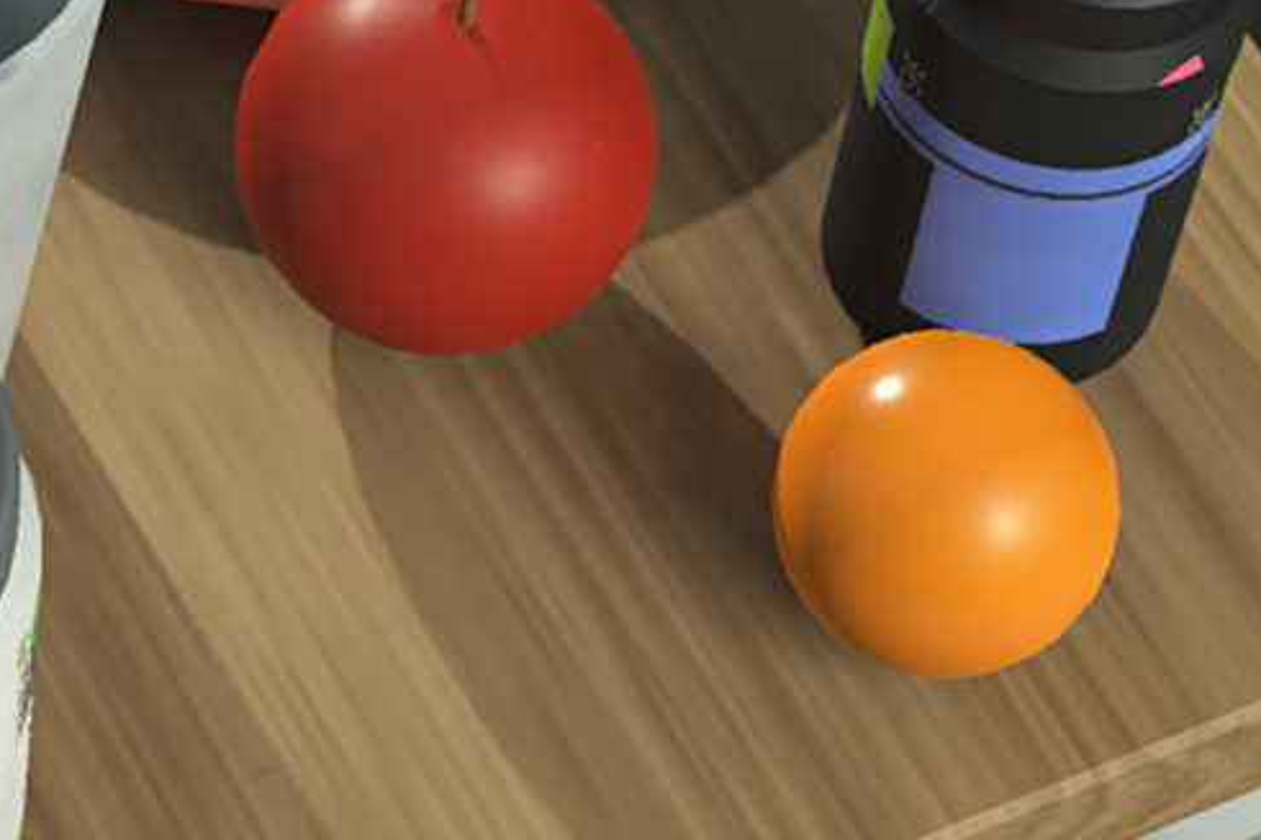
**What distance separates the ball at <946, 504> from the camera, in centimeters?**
90.9 cm

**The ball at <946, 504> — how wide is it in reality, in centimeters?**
5.6 cm

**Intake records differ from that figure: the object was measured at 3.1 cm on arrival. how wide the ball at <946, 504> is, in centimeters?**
3.1 cm

